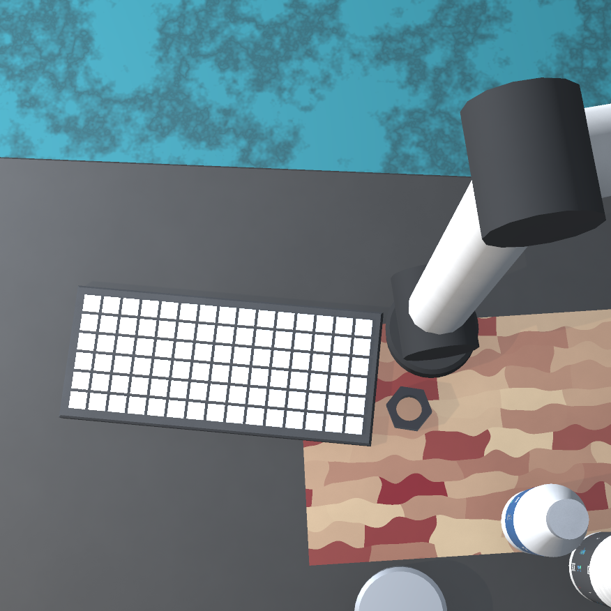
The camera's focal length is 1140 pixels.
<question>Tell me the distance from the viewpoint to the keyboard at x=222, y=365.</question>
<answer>~109.6 centimeters.</answer>
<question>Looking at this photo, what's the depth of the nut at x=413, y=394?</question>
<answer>~108.5 centimeters.</answer>
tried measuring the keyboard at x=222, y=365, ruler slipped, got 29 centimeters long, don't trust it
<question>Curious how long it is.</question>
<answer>~30 centimeters.</answer>
